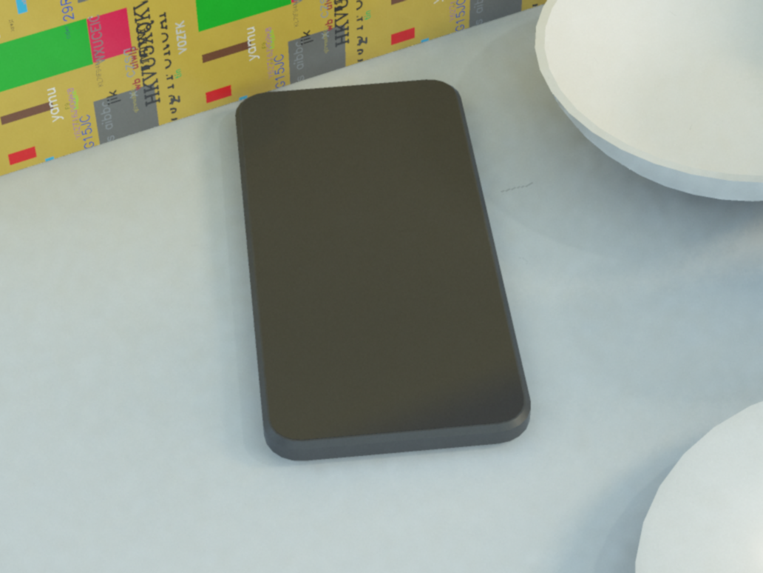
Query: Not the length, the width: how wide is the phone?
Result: 74 mm
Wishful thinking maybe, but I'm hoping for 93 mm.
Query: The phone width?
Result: 74 mm
